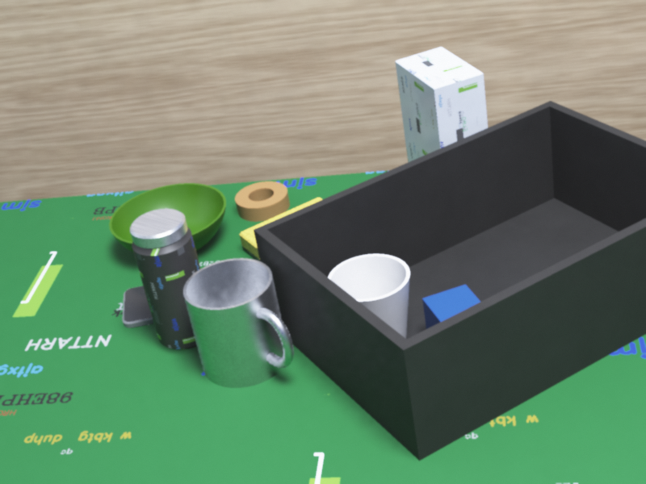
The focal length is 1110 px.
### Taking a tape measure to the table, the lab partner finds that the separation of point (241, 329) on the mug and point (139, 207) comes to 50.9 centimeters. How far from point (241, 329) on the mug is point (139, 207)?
50.9 centimeters

